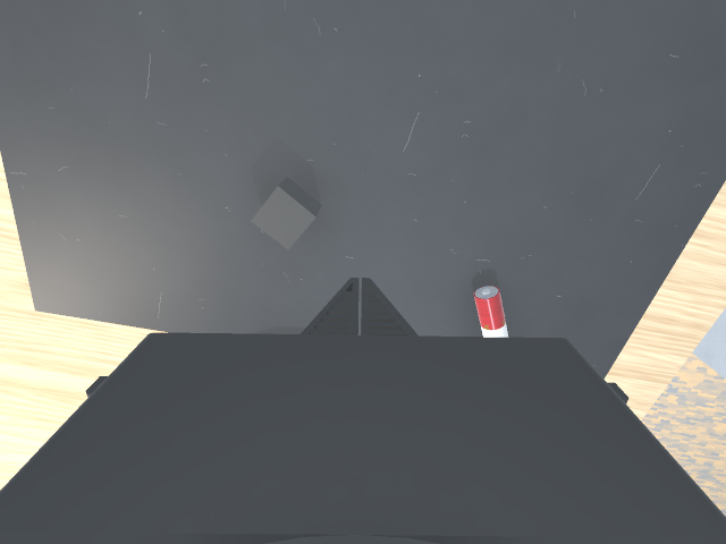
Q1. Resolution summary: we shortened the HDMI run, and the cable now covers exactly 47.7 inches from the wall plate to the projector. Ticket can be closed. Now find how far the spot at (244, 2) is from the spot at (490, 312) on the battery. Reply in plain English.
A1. Straight line: 11.1 inches.

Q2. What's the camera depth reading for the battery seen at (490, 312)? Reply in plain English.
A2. 12 inches.

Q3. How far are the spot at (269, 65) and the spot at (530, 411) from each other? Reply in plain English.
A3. About 10.4 inches apart.

